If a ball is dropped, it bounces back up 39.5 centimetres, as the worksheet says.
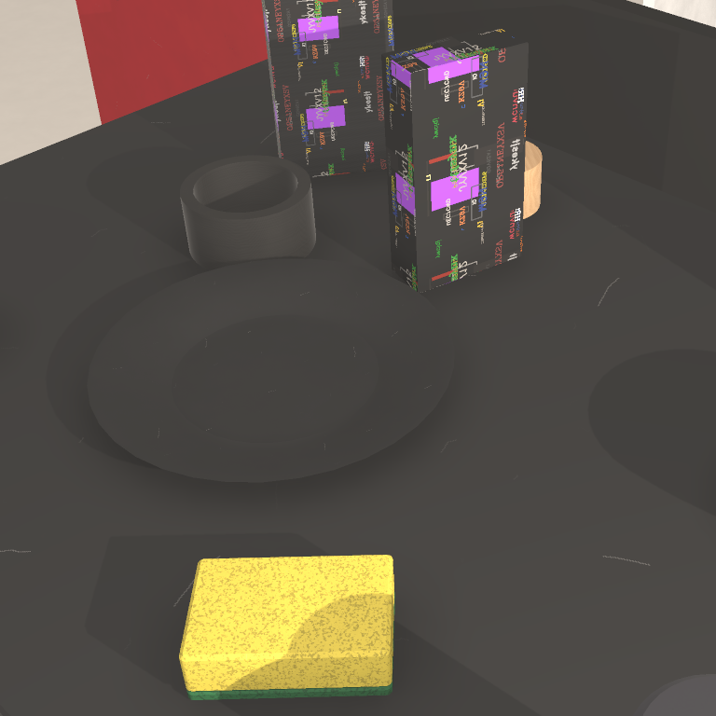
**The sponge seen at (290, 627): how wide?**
About 6.9 centimetres.

